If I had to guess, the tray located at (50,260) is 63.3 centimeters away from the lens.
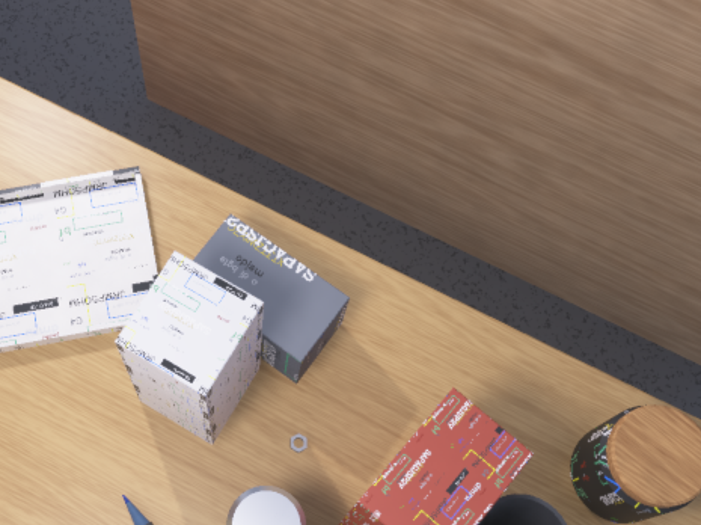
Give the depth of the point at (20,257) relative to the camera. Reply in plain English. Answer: Roughly 90.8 centimeters.
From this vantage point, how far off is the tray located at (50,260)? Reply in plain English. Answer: It's roughly 91 centimeters from the lens.
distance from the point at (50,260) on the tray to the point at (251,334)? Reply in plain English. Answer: Looks like 25.1 centimeters.
